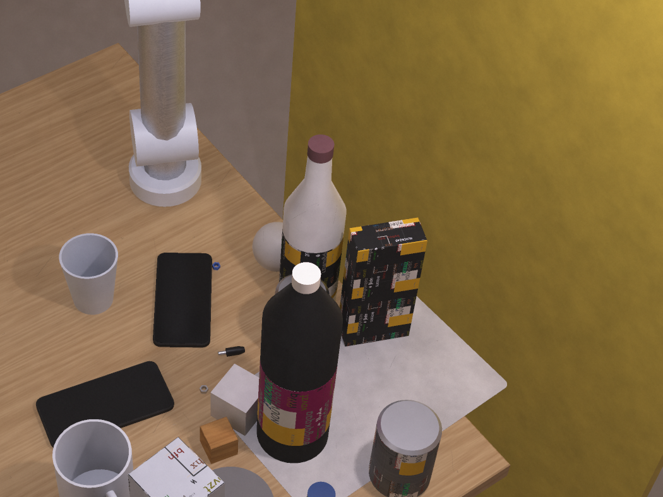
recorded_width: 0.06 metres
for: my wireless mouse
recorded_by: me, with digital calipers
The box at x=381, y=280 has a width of 0.09 metres.
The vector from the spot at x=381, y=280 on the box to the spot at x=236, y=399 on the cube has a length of 0.23 metres.
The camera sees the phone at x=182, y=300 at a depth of 1.74 metres.
